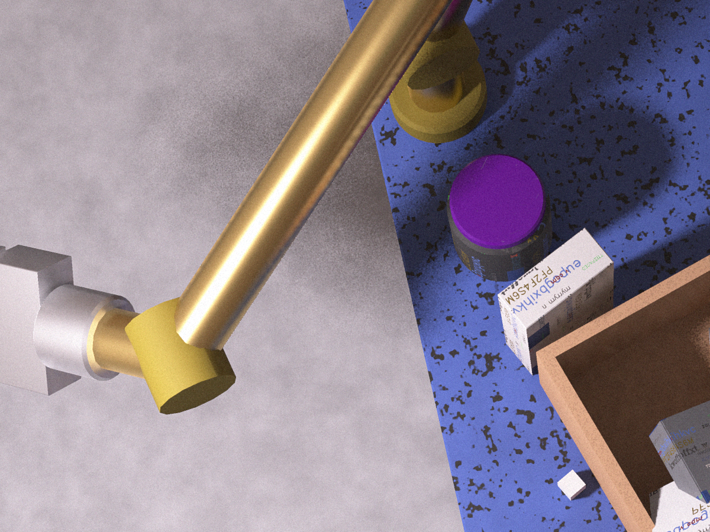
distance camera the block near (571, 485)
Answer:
202 cm
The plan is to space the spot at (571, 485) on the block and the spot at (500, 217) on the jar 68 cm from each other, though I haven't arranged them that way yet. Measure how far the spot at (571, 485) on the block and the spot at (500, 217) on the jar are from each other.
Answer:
24 cm
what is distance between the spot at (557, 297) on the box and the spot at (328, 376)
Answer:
97 cm
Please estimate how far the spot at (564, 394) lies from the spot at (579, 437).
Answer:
6 cm
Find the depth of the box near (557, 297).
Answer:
190 cm
